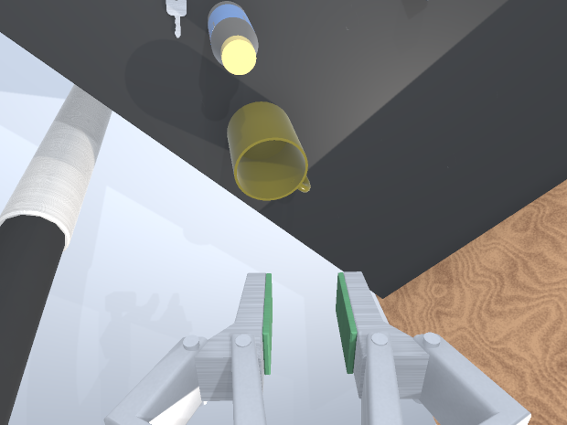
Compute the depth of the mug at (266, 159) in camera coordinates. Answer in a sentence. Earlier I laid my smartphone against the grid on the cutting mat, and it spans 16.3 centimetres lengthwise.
The depth of the mug at (266, 159) is 52.9 centimetres.

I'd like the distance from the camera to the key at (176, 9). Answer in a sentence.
In camera coordinates, the key at (176, 9) has a depth of 39.3 centimetres.

